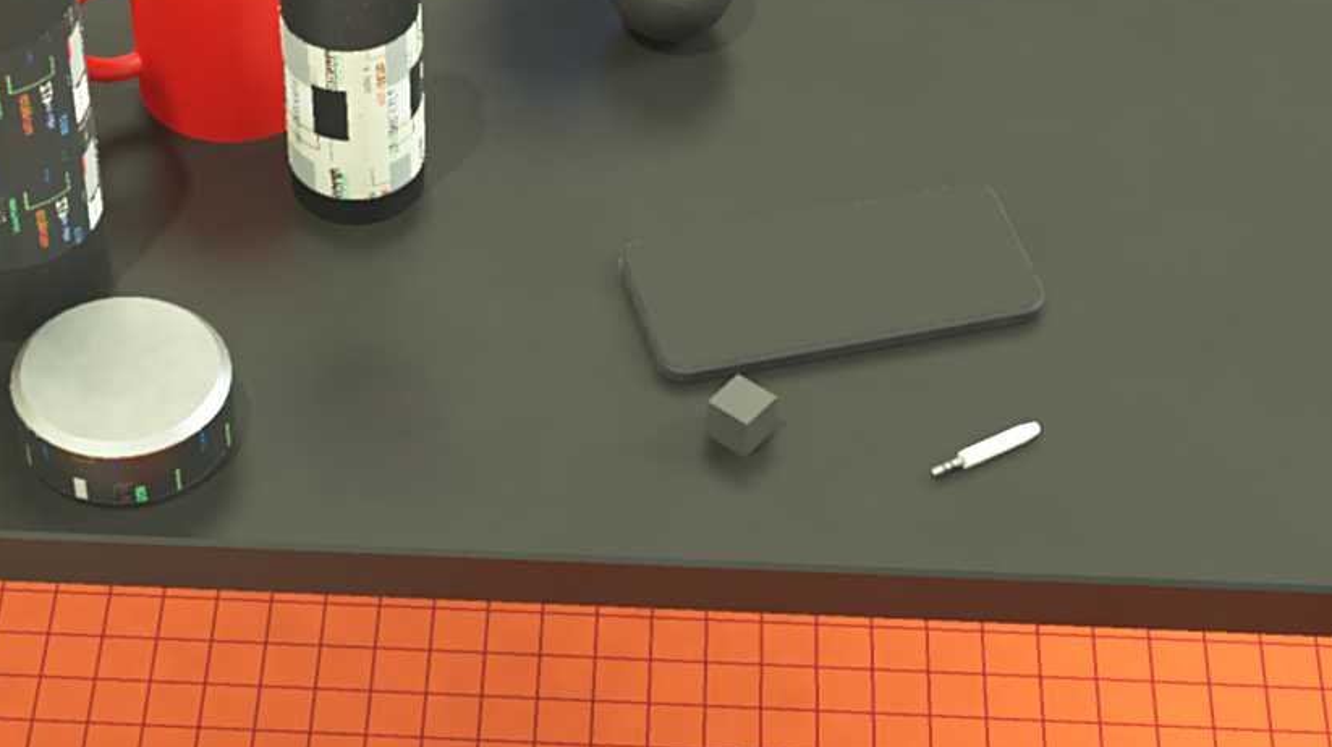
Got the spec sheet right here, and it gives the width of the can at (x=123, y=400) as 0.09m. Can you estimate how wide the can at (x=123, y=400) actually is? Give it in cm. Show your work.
Real span = 9.0 cm (as stated)
There's nothing to calculate: the width is 9.0 cm.
